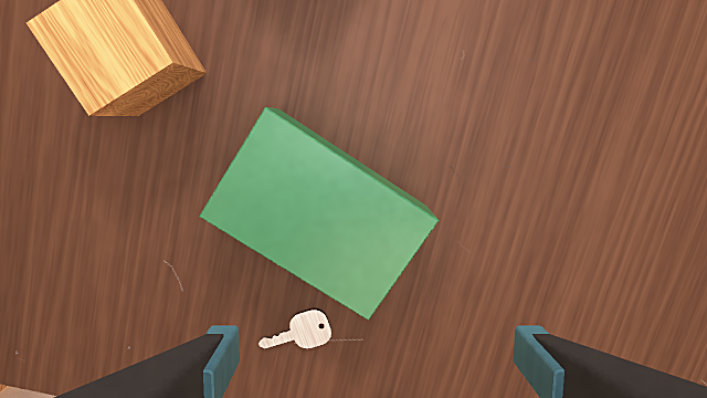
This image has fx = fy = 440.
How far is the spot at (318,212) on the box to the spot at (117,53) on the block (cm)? It comes to 13 centimeters.
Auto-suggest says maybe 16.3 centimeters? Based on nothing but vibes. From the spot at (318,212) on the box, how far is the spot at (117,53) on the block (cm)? They're about 13 centimeters apart.
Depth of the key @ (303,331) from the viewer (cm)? Roughly 29.9 centimeters from the viewpoint.
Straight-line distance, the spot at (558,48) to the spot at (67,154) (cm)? Approximately 31.6 centimeters.
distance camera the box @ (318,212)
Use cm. I'd say 24.3 centimeters.
